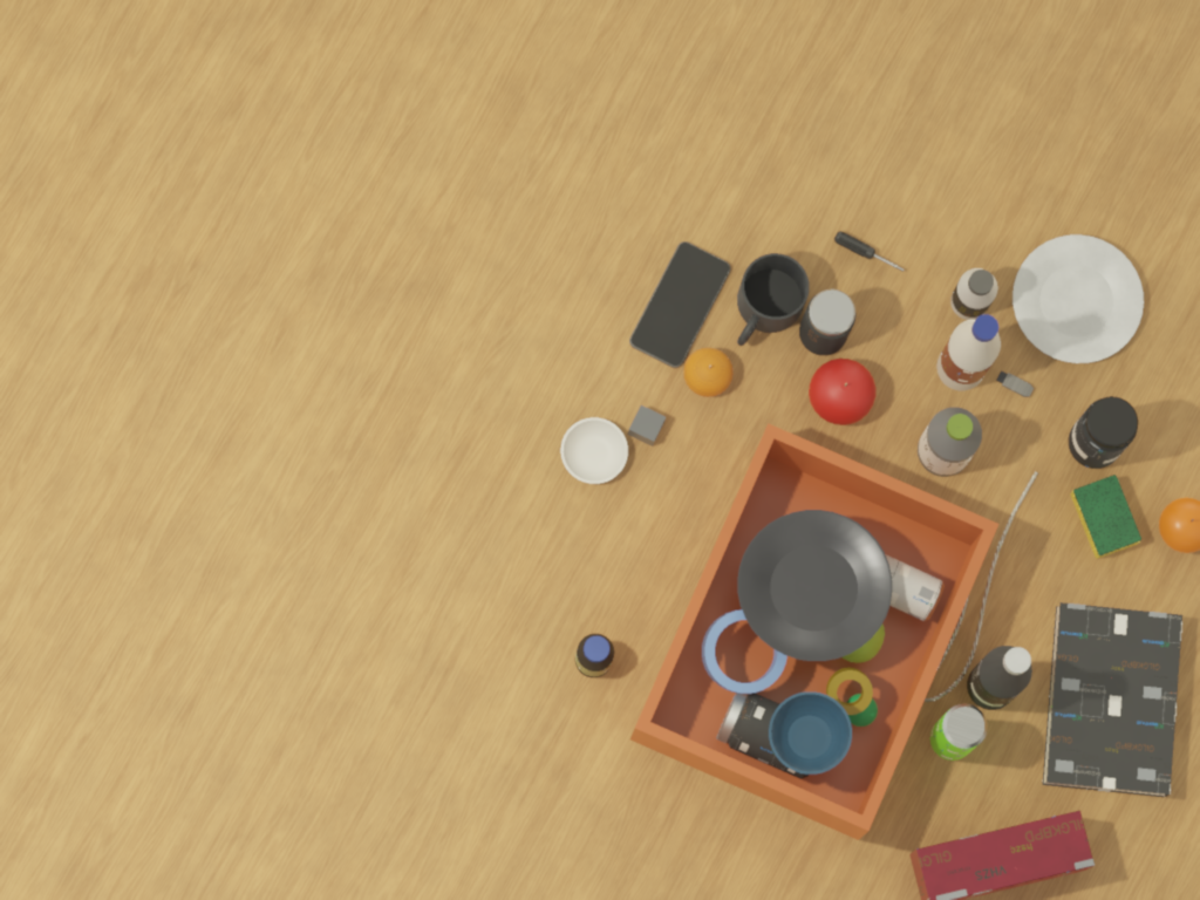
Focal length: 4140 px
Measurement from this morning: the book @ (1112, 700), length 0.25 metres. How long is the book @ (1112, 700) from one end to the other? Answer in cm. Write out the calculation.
Actual size ≈ 25.0 cm (your figure)
Answer: 25.0 cm
